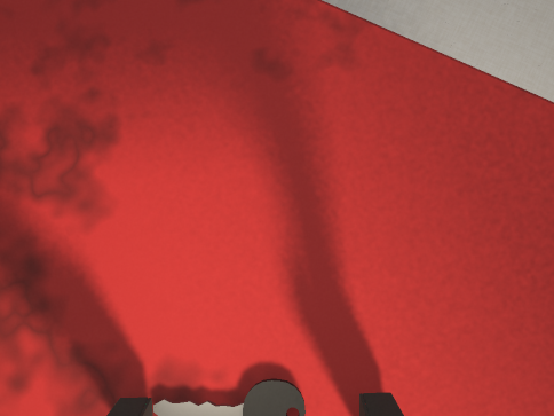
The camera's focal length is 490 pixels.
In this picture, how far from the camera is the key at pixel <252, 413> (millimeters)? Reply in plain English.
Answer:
Maybe 149 mm.
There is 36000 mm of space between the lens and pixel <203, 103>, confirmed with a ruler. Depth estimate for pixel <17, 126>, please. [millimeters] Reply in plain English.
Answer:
The depth is 173 mm.
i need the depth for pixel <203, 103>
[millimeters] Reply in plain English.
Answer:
I think there's been a mix-up: it looks like 172 mm, not 36000 mm.
